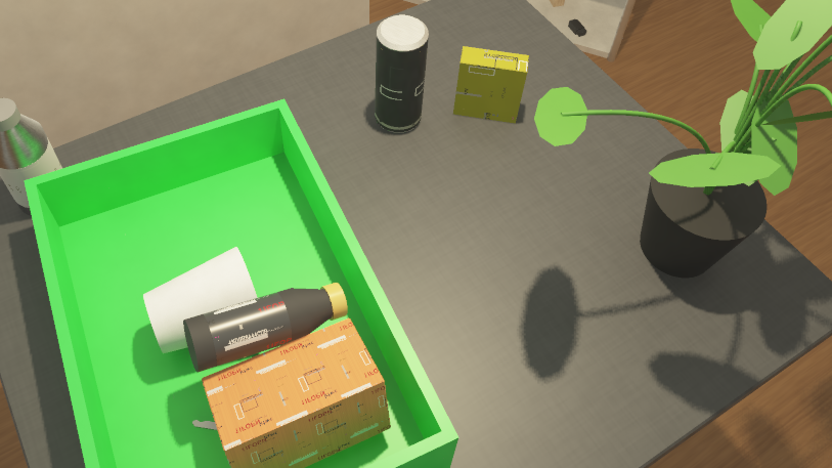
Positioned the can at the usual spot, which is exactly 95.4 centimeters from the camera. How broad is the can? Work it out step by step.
Distance ~ 95.4 cm, as given
Edge pixels: (376, 72), (424, 75)
Span in the image = sqrt((424 - 376)**2 + (75 - 72)**2) = 48 px
Focal length ~ 780 px
Physical span = distance * span in the image / focal length = 95.4 * 48 / 780 = 5.9 cm
